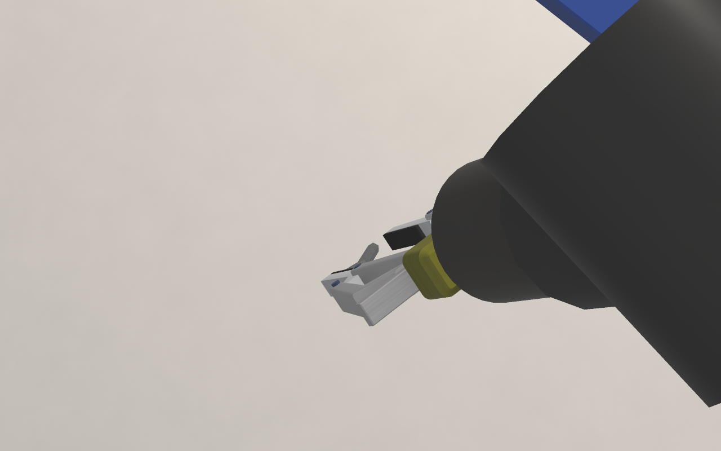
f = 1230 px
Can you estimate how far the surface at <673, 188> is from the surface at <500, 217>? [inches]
4 inches.
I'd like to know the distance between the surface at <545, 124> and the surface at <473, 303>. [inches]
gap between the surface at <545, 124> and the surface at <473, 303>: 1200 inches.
1200 inches can't be right. It looks like about 47.8 inches.
